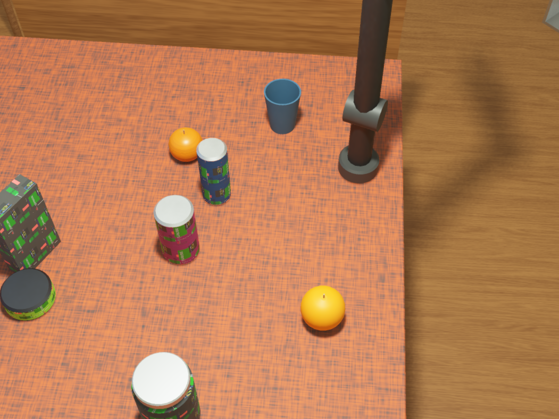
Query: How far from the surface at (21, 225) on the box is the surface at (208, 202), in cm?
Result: The distance is about 33 cm.
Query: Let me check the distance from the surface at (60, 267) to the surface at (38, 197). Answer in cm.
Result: Roughly 15 cm.
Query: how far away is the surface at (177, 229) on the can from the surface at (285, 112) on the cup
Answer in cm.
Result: They're about 35 cm apart.
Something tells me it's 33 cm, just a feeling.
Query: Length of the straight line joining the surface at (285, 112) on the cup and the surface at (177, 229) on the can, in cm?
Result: My estimate is 35 cm.
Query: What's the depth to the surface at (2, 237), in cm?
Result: Approximately 121 cm.
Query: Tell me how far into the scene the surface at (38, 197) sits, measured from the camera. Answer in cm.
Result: 124 cm from the camera.
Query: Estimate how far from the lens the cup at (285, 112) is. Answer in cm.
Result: 144 cm.
